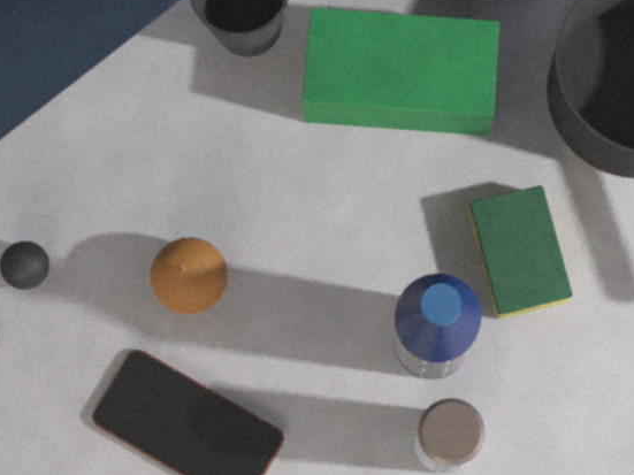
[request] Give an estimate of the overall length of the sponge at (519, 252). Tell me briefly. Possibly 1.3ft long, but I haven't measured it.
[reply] 0.3ft, roughly.
